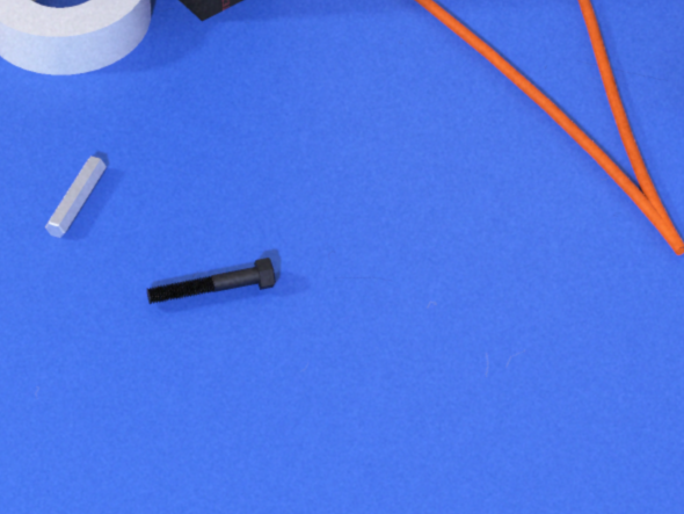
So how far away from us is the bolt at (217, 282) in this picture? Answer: Roughly 746 millimetres.
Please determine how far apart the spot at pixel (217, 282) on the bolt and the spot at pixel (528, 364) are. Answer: Roughly 106 millimetres.
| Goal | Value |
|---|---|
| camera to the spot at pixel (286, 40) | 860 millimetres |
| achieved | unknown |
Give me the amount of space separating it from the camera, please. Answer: Roughly 836 millimetres.
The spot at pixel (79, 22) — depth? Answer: Roughly 813 millimetres.
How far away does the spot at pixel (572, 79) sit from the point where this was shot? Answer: Roughly 822 millimetres.
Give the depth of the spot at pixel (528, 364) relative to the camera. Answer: Roughly 733 millimetres.
